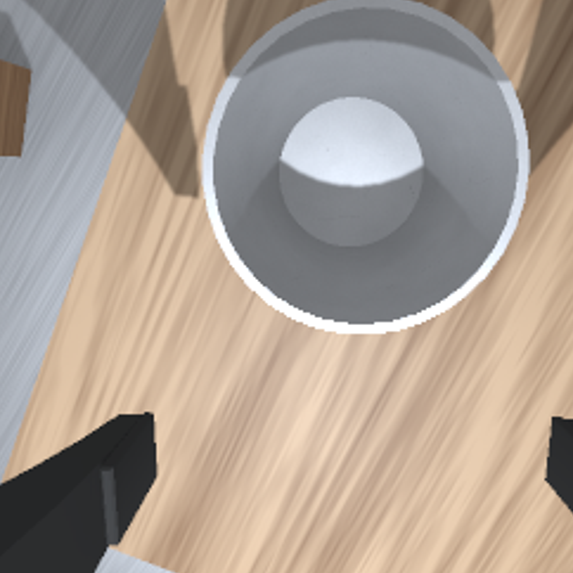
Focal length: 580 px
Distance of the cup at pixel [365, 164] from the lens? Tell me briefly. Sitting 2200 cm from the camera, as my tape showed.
About 23.8 cm, going by the photo. Is 2200 cm a typo?
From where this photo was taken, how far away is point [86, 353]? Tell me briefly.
Roughly 26.5 cm from the viewpoint.
